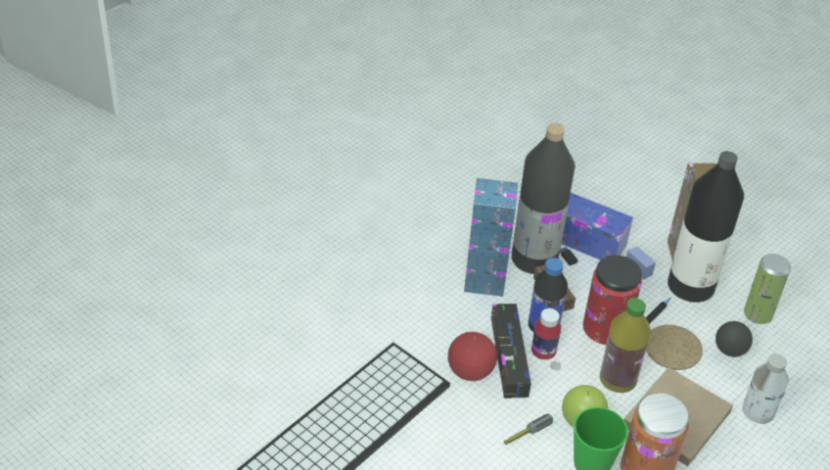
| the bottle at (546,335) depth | 2.14 metres. |
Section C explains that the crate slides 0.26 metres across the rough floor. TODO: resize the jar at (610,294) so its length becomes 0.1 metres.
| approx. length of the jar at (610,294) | 0.16 metres. |
